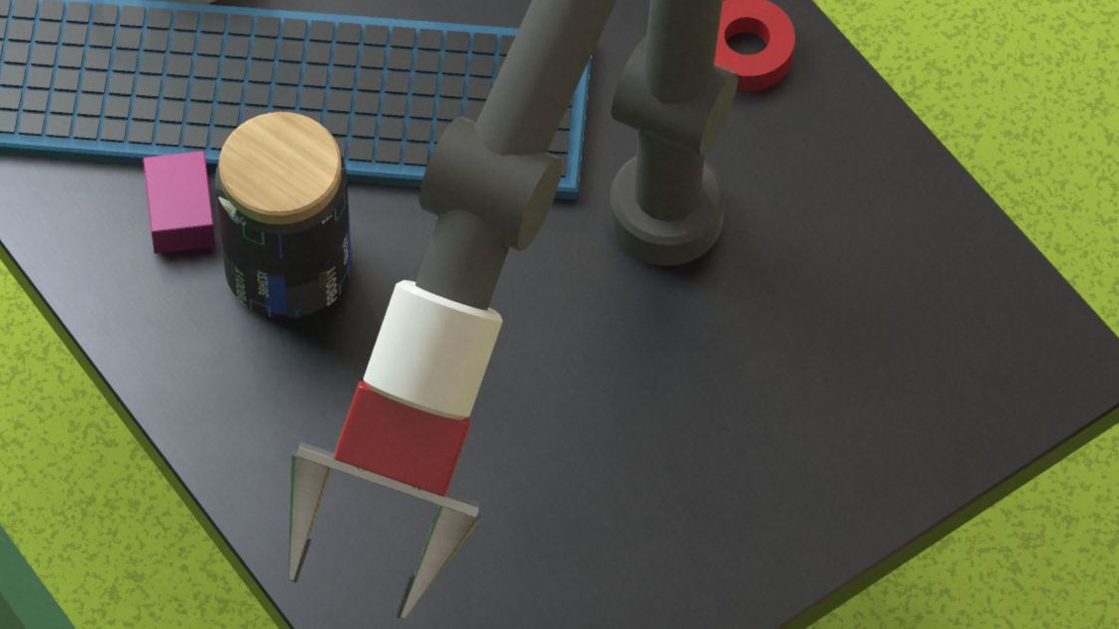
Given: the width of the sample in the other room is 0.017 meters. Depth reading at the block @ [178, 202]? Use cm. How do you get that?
Real span ≈ 4.1 cm
Edges: (149, 205), (209, 198)
Span in the image = √((209 − 149)² + (205 − 198)²) = 60 px
Focal length ≈ 4190 px
Distance from the camera = focal length × real span / span in the image = 4190 × 4.1 / 60 = 286.3 cm
